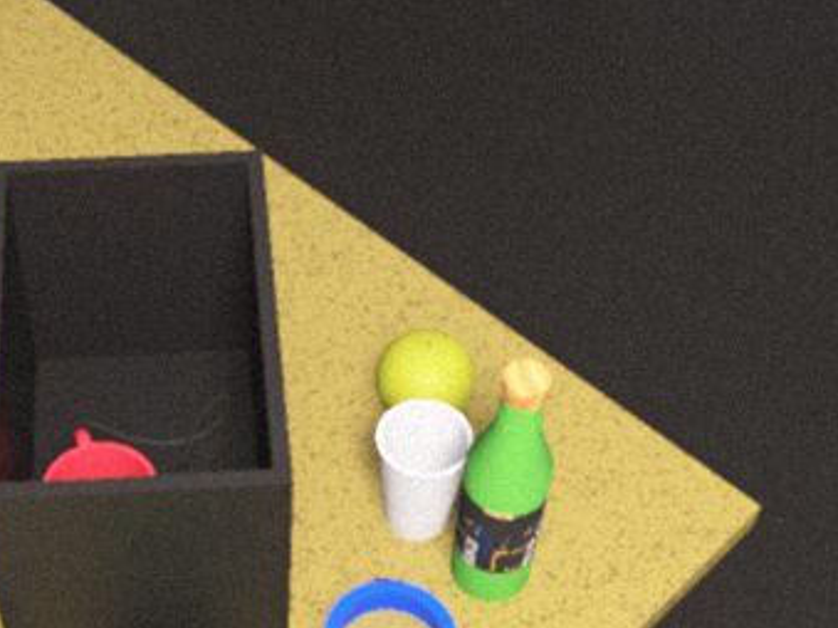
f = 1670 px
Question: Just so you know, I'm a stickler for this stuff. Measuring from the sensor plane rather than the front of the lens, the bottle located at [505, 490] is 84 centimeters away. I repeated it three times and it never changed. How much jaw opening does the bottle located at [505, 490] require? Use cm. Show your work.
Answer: Depth ≈ 84.0 cm (as stated)
Edge pixels: (466, 473), (547, 488)
Span in the image = √((547 − 466)² + (488 − 473)²) = 82 px
Physical span = depth × span in the image / focal length = 84.0 × 82 / 1670 = 4.1 cm
